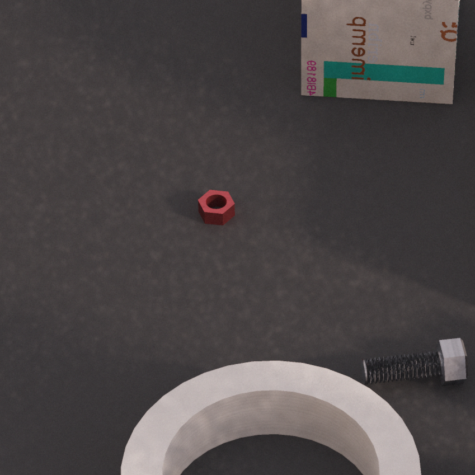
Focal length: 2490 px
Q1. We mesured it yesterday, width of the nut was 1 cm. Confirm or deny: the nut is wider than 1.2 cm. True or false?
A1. False

